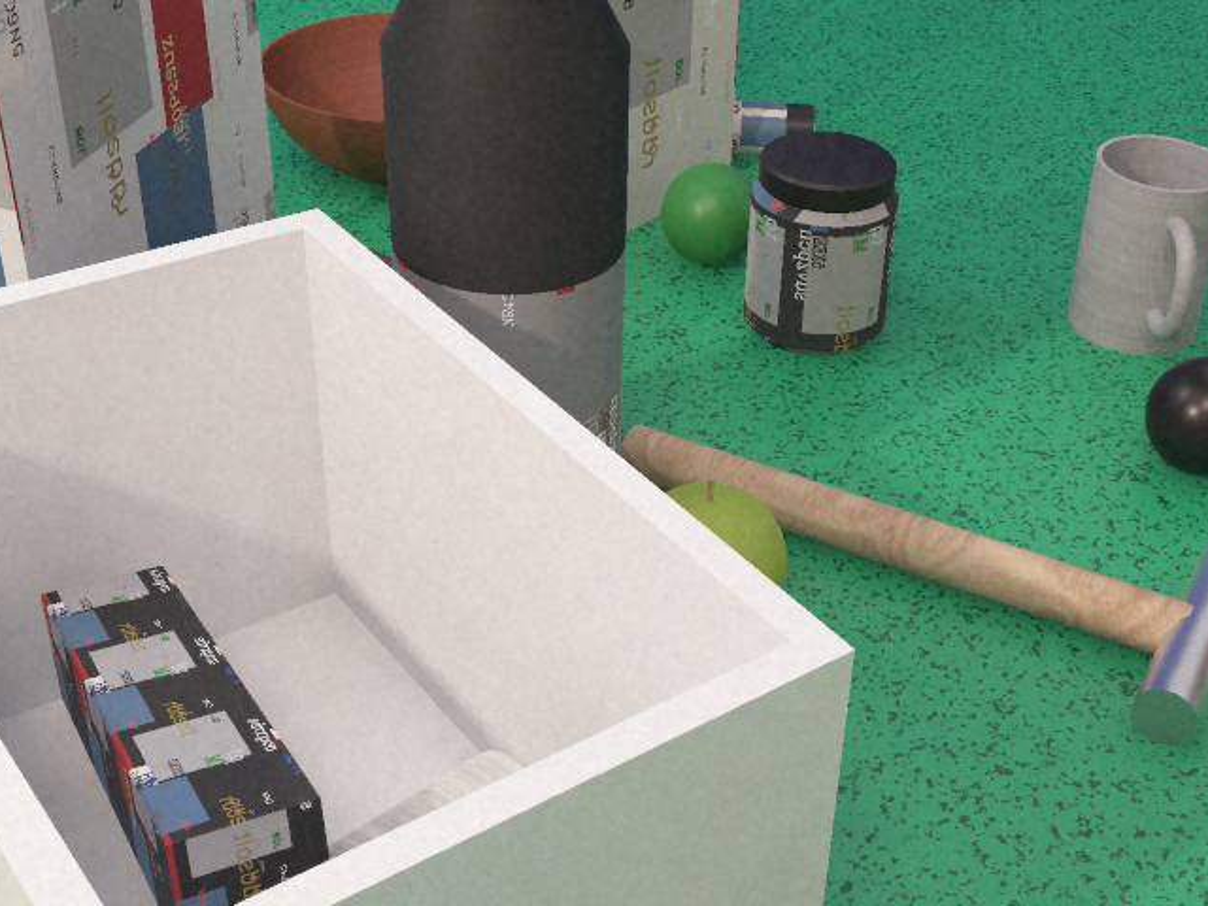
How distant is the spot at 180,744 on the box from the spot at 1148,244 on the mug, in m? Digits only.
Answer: 0.571
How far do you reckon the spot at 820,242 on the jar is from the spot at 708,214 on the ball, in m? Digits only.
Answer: 0.102
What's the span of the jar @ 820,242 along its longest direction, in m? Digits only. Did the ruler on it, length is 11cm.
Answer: 0.11
